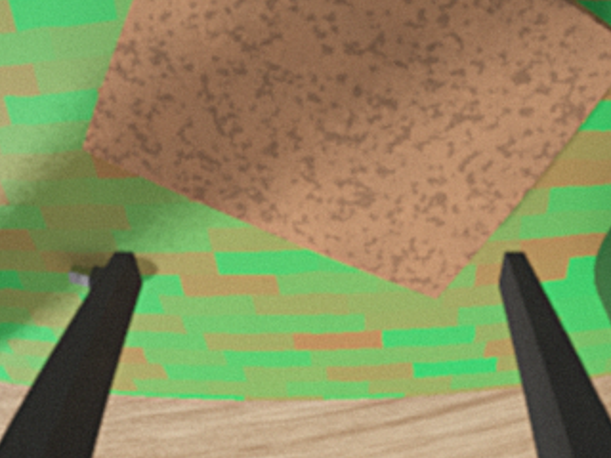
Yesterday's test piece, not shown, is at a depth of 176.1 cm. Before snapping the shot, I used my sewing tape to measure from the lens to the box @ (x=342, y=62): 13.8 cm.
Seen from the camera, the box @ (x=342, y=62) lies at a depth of 13.8 cm.
